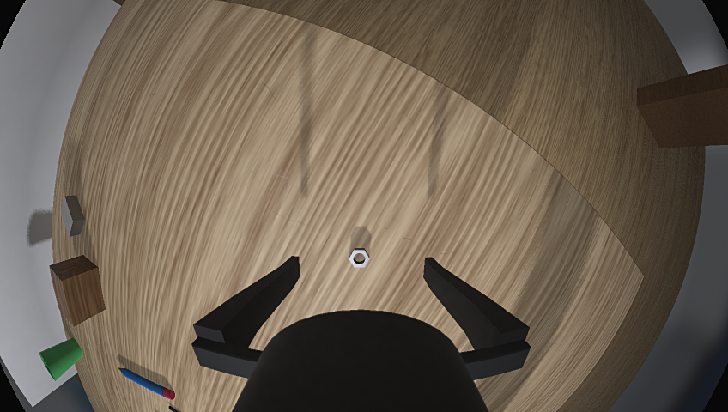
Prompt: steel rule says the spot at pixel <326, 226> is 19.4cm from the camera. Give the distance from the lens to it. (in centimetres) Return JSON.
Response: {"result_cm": 19.4}

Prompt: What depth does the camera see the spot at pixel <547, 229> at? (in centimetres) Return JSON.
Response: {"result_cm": 19.6}

